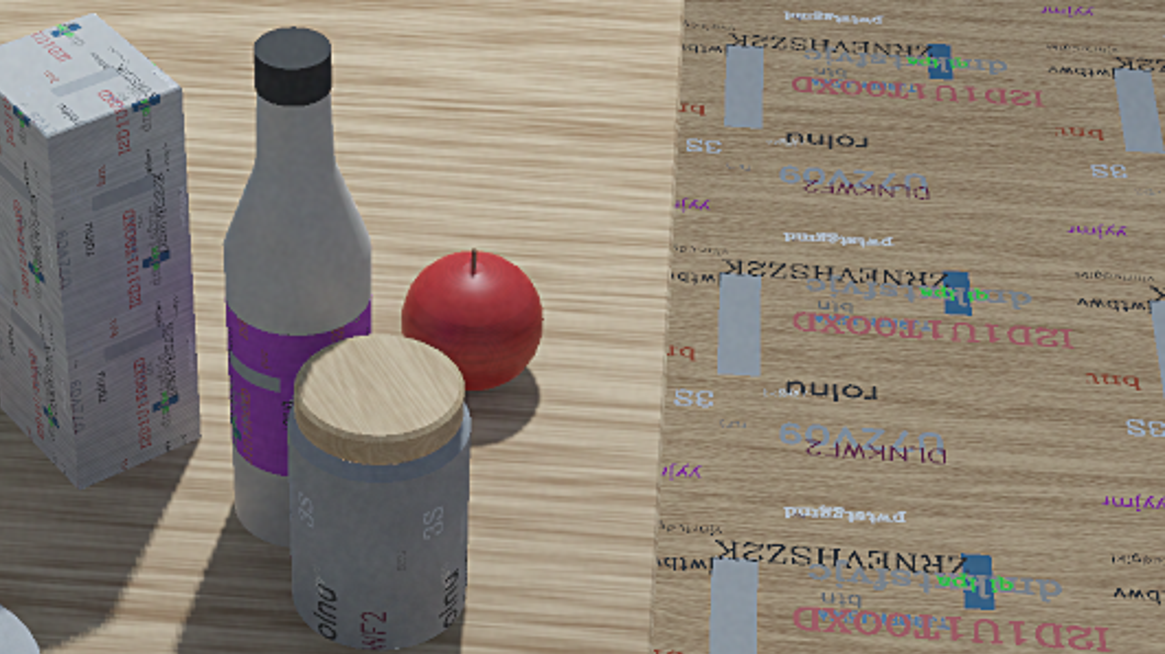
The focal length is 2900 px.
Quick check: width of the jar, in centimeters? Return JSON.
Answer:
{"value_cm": 7.1}
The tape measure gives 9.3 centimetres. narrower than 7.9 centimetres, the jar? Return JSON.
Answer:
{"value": false}
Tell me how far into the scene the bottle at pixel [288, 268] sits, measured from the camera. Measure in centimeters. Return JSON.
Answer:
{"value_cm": 150.7}
